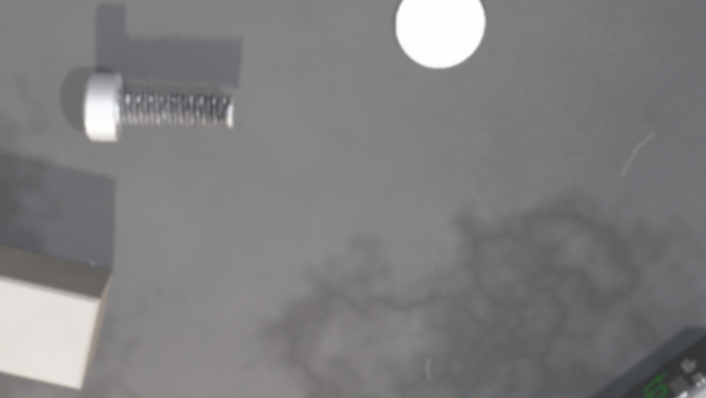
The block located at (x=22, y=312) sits 30.2 centimetres from the camera.
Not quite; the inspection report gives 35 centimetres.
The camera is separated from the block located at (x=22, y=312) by 35 centimetres.
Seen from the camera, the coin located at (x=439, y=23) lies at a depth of 35.8 centimetres.
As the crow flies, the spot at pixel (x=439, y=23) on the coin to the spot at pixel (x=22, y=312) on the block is 16.6 centimetres.
